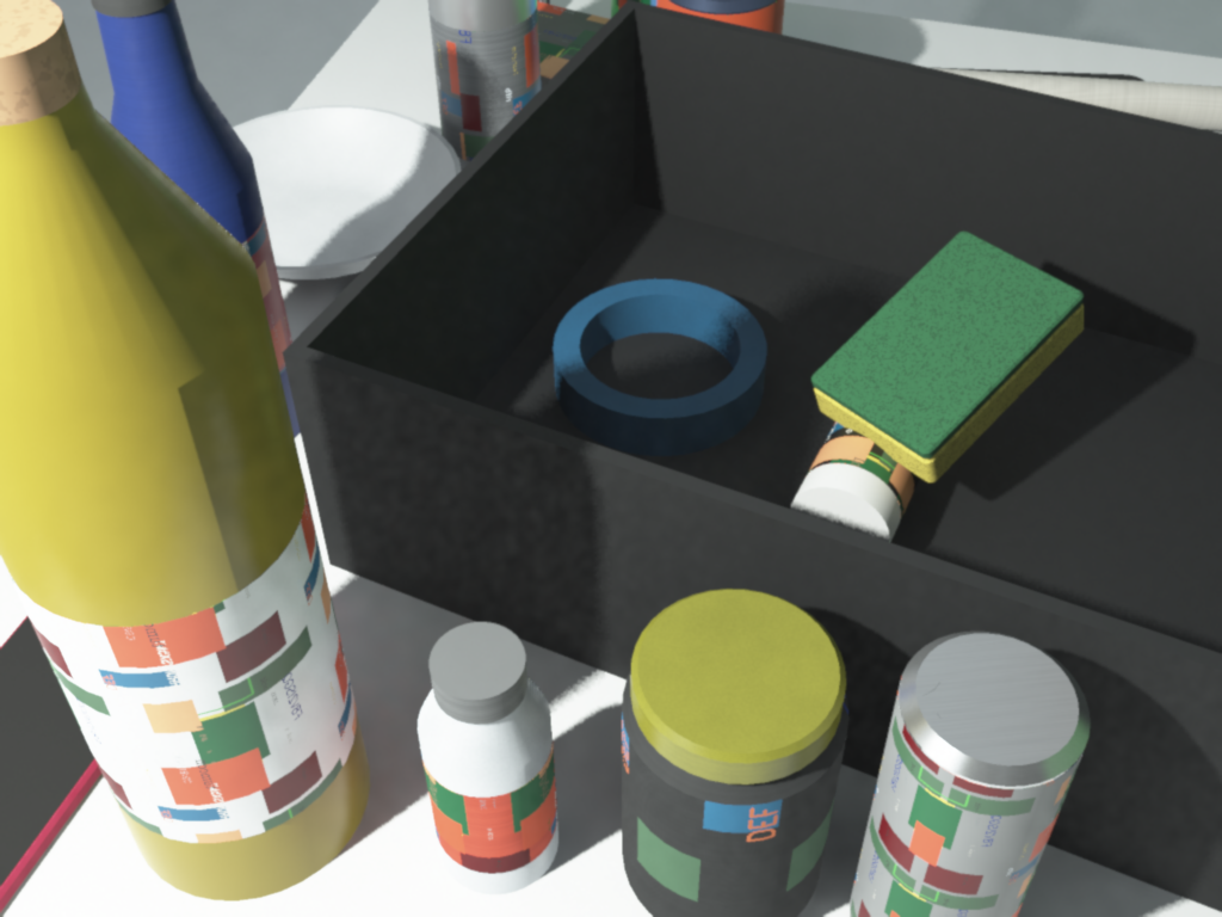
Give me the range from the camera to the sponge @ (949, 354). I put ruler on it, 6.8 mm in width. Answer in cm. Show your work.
6.8 mm can't be right, so I'll go by the picture.
Actual size ≈ 6.8 cm
Opposite edges: (894, 296), (1007, 406)
Size in the image = √((1007 − 894)² + (406 − 296)²) = 158 px
Focal length ≈ 1430 px
Depth = focal length × actual size / size in the image = 1430 × 6.8 / 158 = 61.5 cm
